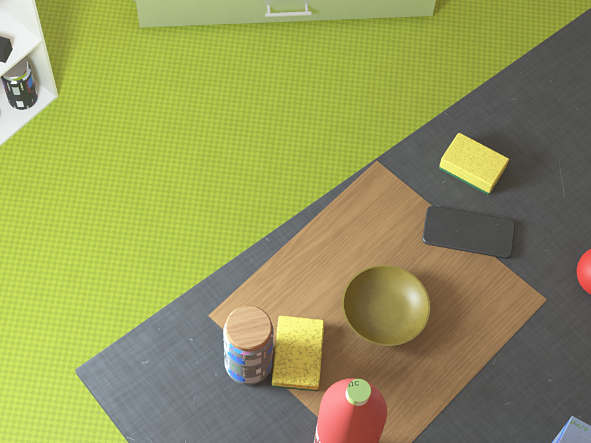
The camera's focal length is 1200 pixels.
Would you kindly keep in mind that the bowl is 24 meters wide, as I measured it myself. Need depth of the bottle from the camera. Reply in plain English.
Its depth is about 1.54 meters.
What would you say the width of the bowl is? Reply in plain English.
About 0.14 meters, going by the photo. Is 24 meters a typo?
